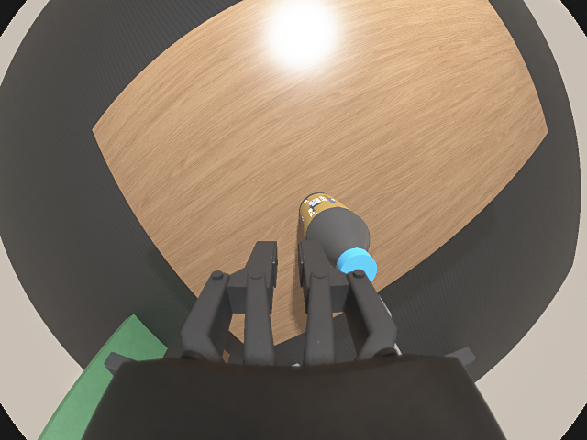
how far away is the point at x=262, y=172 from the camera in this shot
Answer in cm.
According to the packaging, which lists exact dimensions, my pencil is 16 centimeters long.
33.5 centimeters
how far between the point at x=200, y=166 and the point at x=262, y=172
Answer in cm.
10.7 centimeters
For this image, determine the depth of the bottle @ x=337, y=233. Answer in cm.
18.6 centimeters
